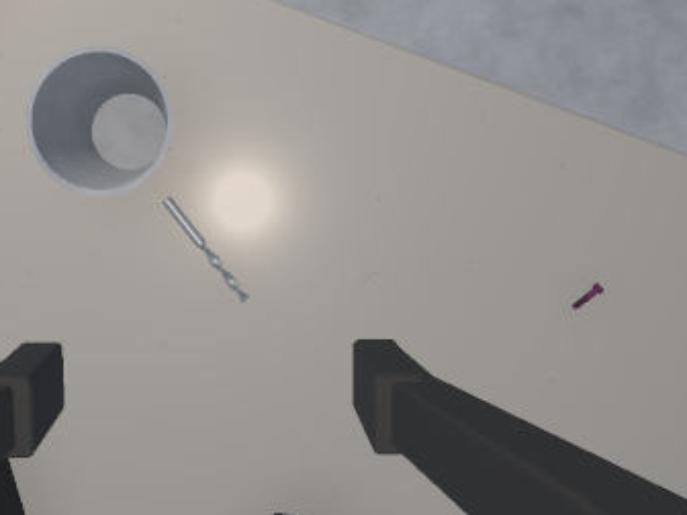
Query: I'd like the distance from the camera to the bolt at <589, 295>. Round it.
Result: In camera coordinates, the bolt at <589, 295> has a depth of 46 cm.
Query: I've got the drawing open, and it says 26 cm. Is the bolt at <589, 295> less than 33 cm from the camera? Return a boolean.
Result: true
